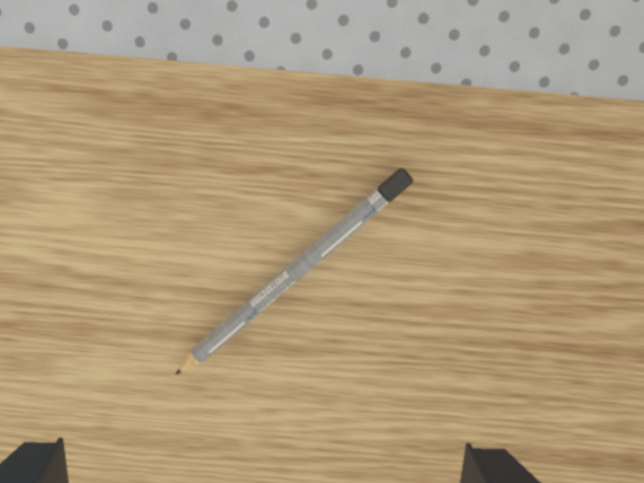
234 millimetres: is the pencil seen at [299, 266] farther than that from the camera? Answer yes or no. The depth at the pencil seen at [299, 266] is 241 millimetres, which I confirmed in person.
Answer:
yes
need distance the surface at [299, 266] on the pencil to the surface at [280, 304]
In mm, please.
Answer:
Straight line: 23 millimetres.
